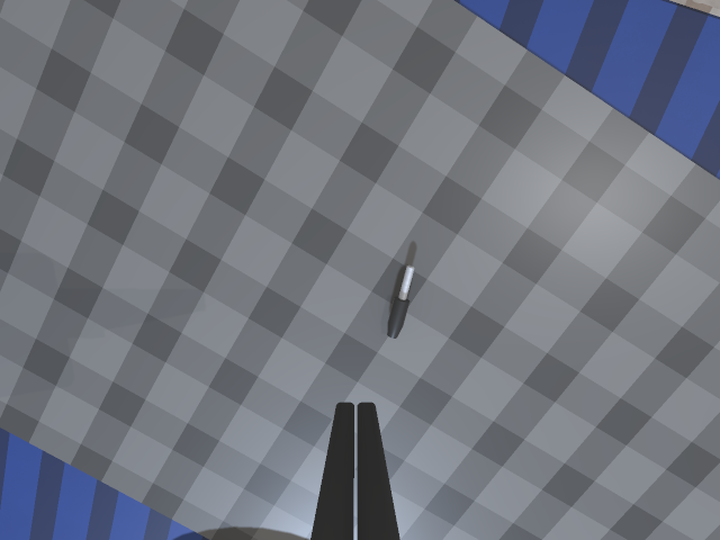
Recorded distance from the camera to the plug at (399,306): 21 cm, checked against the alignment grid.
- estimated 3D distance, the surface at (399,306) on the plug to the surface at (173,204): 12 cm
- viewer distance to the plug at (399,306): 21 cm
